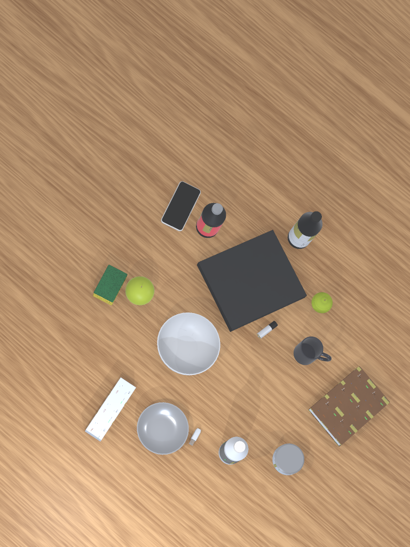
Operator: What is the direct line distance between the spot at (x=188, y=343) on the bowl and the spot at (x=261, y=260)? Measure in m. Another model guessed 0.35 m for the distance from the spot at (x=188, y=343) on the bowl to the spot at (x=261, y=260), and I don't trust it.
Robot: 0.33 m
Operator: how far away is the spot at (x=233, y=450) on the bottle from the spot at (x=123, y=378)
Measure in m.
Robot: 0.37 m
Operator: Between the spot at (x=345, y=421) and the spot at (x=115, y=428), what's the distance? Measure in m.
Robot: 0.65 m
